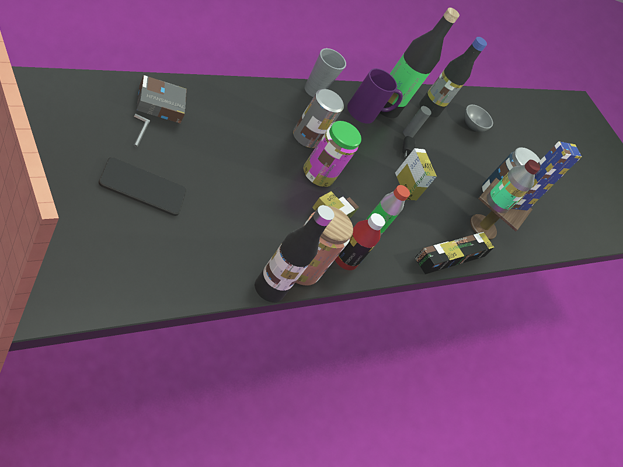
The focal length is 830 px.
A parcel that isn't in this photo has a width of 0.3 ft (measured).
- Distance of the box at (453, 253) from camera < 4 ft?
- Nope.
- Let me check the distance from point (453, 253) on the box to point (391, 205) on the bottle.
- 0.6 ft.
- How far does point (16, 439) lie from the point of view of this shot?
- 6.3 ft.
